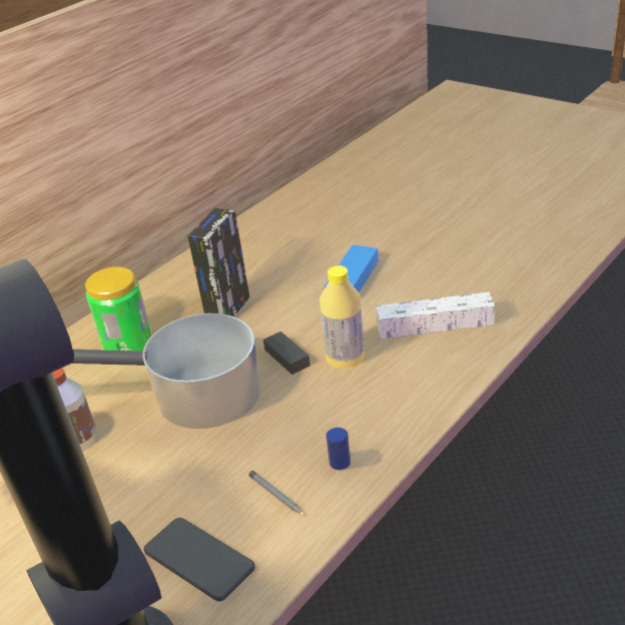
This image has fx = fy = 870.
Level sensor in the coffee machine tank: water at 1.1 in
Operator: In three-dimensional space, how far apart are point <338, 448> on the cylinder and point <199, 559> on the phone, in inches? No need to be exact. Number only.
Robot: 9
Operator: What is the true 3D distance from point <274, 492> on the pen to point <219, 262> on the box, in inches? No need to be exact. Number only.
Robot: 18
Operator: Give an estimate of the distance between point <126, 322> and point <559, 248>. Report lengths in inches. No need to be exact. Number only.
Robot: 31
